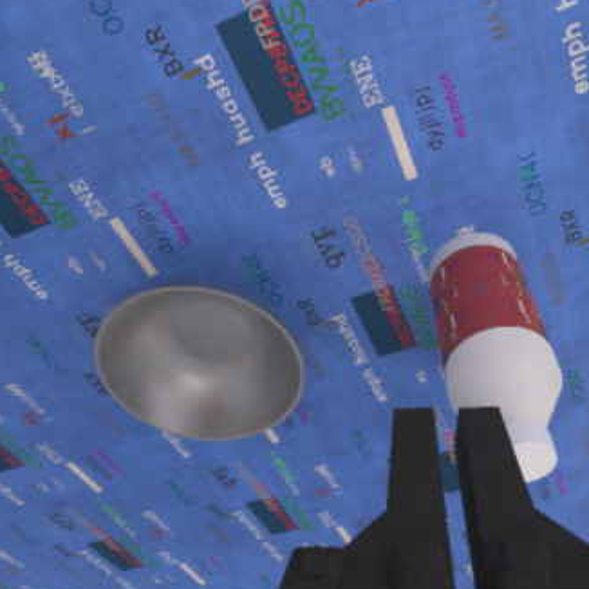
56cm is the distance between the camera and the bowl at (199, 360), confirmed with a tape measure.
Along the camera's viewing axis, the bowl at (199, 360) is 56cm out.
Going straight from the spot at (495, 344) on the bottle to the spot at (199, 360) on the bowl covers 28.8cm.
